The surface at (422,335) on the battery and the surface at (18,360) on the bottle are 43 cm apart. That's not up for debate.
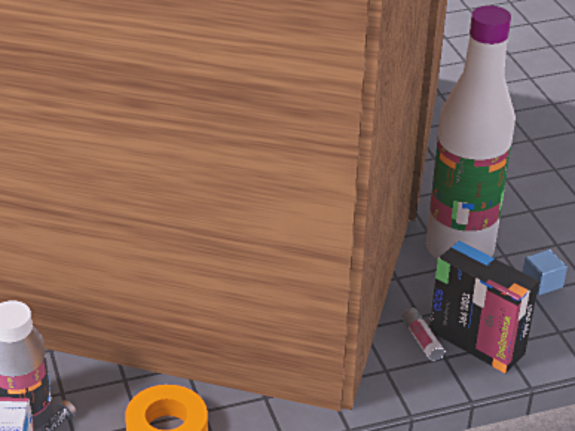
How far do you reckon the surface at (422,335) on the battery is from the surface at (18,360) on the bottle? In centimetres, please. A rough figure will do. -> 43 cm.
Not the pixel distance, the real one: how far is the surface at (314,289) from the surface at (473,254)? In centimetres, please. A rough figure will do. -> 21 cm.
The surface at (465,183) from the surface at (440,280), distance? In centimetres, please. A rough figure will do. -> 12 cm.
